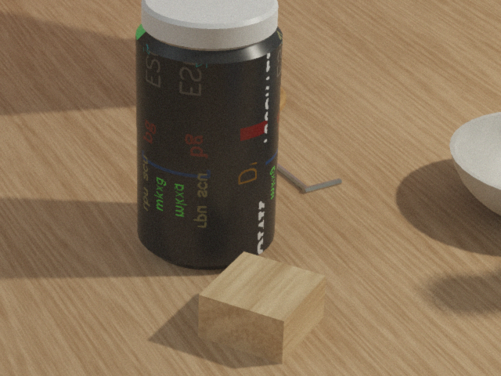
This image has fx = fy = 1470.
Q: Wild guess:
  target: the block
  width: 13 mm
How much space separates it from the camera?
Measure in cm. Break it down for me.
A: True size ≈ 6.4 cm
Opposite edges: (204, 289), (316, 323)
Size in pixels = √((316 − 204)² + (323 − 289)²) = 117 px
Depth = focal length × true size ÷ size in pixels = 1470 × 6.4 ÷ 117 = 80.4 cm
